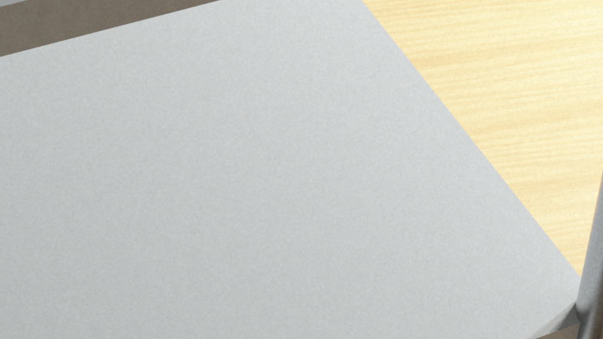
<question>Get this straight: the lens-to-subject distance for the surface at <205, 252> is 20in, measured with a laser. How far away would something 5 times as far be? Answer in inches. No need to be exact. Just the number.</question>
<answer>100</answer>
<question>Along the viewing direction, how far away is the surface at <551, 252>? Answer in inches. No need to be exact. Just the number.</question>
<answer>20</answer>
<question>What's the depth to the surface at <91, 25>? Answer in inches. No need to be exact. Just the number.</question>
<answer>13</answer>
